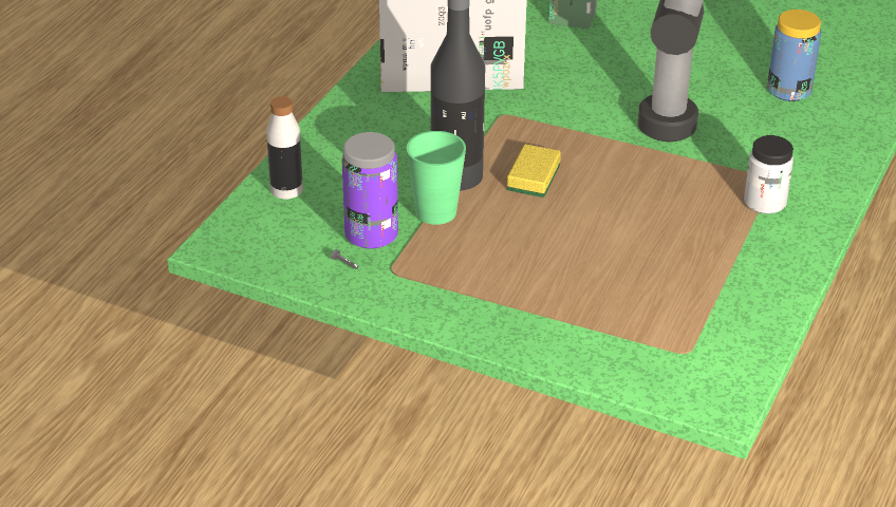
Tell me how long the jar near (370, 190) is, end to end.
16 centimetres
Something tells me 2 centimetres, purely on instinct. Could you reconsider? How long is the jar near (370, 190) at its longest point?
16 centimetres
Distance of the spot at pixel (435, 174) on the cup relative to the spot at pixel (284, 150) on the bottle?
22 centimetres
